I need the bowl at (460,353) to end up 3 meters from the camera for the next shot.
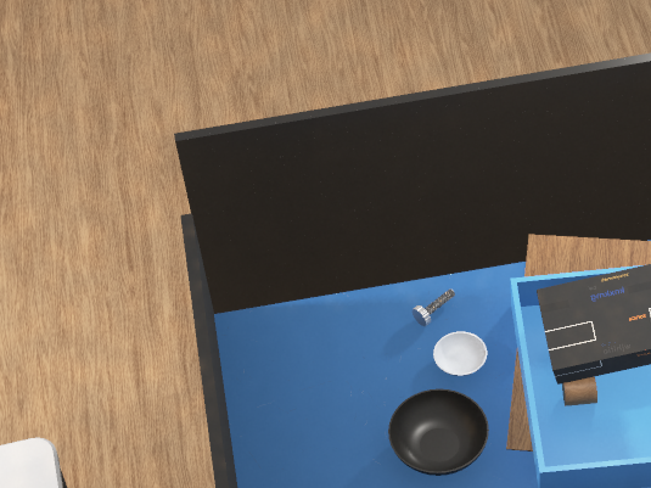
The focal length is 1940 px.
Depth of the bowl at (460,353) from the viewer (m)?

3.38

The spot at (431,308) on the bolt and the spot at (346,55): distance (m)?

1.47

